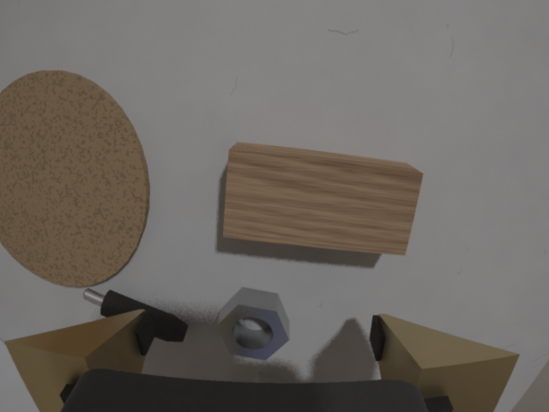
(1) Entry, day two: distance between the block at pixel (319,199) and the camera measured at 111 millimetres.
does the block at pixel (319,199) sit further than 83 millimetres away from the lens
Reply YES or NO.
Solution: YES
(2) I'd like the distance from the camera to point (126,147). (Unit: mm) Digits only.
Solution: 122
